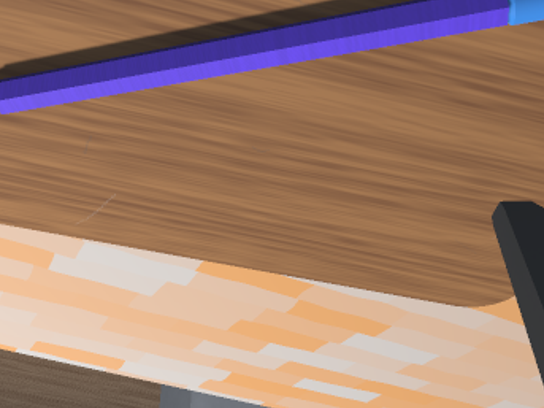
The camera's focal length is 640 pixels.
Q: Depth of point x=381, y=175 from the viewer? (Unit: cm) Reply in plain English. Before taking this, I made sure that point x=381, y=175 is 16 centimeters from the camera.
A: 16 centimeters from the camera.
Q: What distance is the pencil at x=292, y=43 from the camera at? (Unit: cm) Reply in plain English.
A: 11.7 centimeters.
